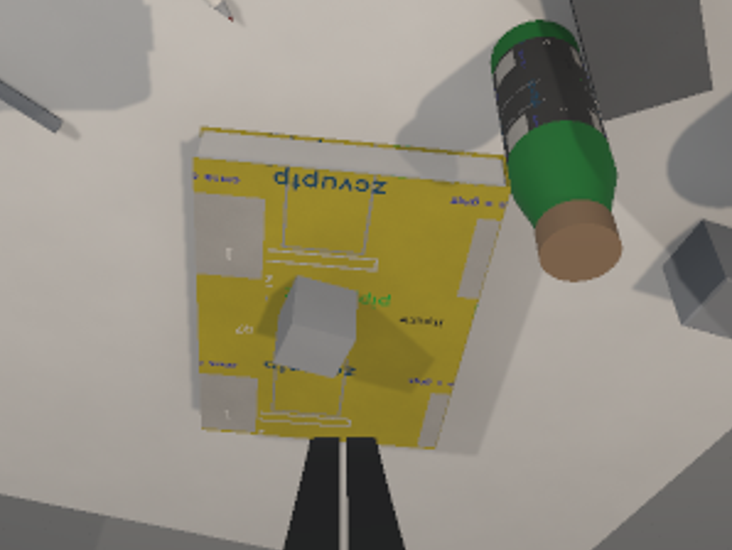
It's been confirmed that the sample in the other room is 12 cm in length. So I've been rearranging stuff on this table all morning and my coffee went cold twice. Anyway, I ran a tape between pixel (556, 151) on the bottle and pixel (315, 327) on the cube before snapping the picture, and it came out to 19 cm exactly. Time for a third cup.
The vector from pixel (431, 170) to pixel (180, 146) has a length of 14 cm.
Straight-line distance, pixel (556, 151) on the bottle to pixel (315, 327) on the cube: 19 cm.
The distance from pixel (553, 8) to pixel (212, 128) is 19 cm.
